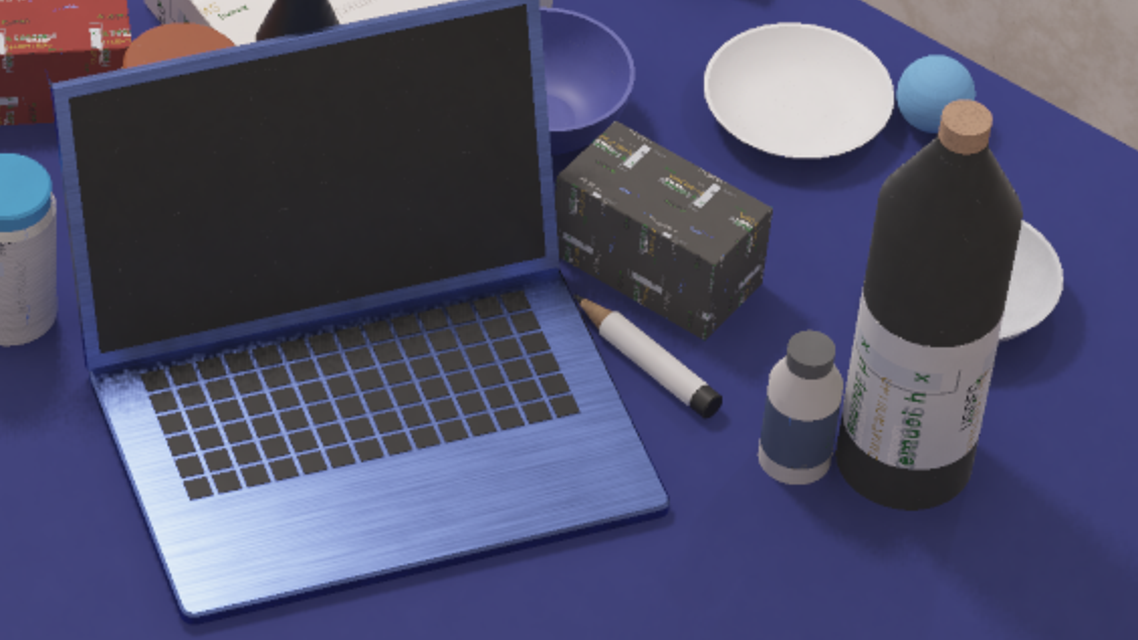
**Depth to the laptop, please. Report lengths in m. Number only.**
3.23

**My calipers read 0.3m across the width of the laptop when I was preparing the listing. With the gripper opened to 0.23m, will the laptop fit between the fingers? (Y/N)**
N.

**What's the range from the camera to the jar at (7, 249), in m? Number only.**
2.9

